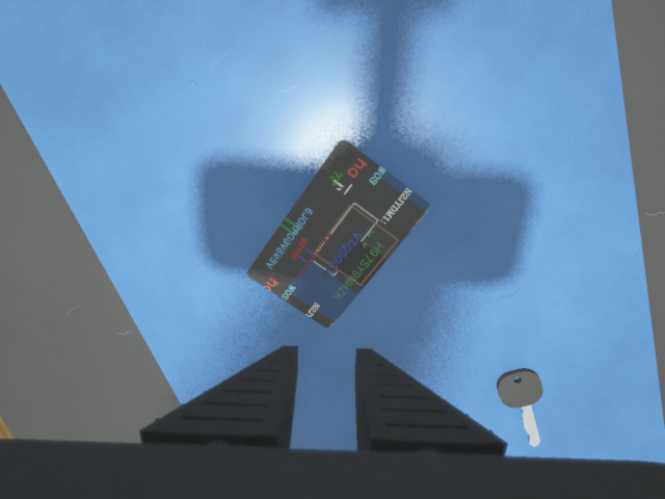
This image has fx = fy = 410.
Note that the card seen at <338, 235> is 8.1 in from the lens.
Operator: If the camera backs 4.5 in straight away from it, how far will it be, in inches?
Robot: 12.6 in
